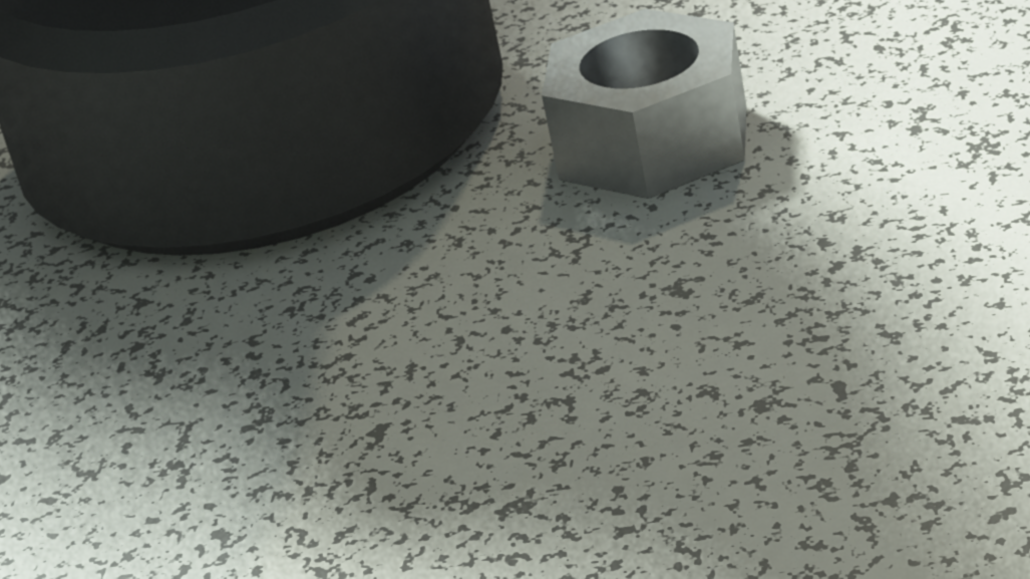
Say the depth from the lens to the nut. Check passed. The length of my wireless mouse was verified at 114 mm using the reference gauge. 307 mm.
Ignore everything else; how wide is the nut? 27 mm.
